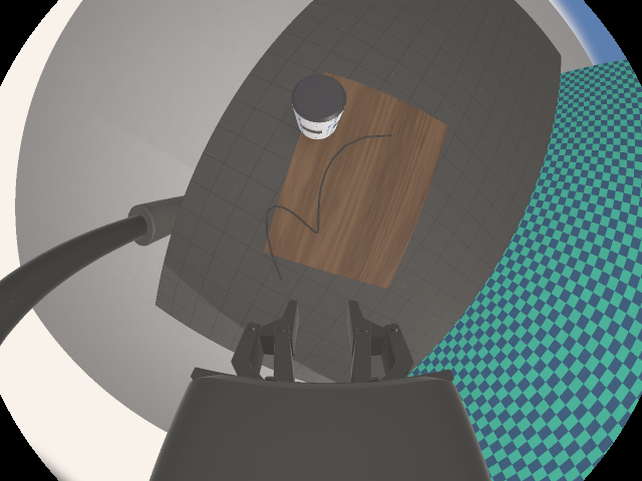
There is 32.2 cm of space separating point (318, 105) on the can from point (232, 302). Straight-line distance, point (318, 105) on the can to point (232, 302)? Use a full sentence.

The direct distance between point (318, 105) on the can and point (232, 302) works out to 32.2 cm.

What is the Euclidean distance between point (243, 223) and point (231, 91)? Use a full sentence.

In the real scene, point (243, 223) and point (231, 91) are separated by 88.1 cm, point to point.

